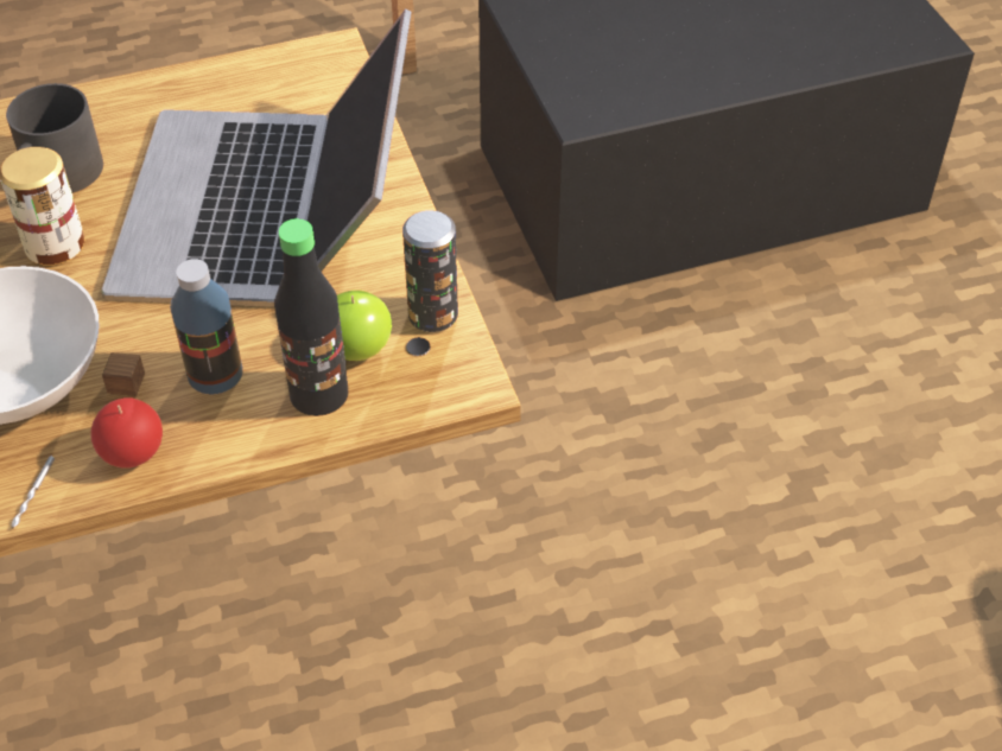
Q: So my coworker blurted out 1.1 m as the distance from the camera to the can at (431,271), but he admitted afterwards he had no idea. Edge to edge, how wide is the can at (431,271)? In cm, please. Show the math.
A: Distance from the camera ~ 146.7 cm
Edges: (405, 272), (456, 270)
Size in pixels = sqrt((456 - 405)**2 + (272 - 270)**2) = 51 px
Focal length ~ 1460 px
Actual size = distance from the camera * size in pixels / focal length = 146.7 * 51 / 1460 = 5.1 cm
